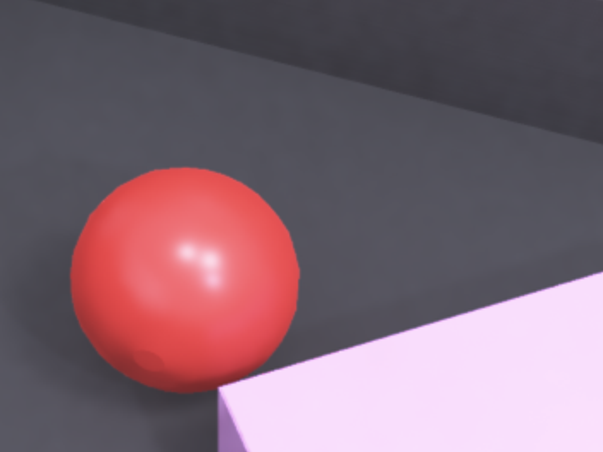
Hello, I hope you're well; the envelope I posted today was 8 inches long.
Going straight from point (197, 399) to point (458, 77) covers 6 inches.
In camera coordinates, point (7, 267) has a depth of 39 inches.
